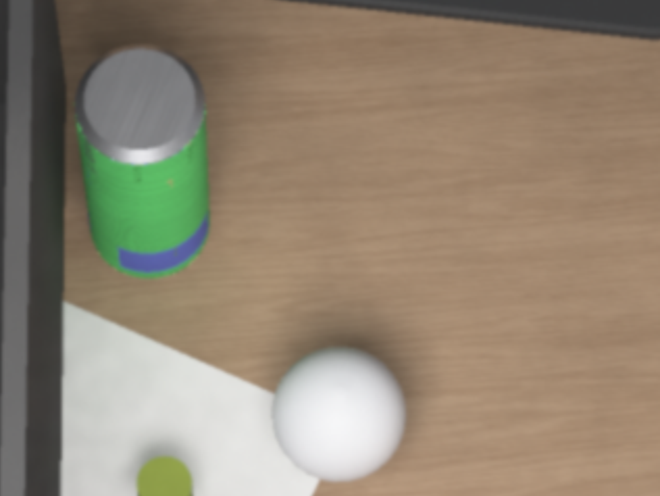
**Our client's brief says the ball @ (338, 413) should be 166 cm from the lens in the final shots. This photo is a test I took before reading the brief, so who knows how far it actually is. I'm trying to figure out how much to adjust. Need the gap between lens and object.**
approx. 137 cm

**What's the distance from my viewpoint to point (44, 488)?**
approx. 130 cm

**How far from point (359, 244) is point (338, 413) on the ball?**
approx. 11 cm

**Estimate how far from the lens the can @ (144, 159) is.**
approx. 133 cm

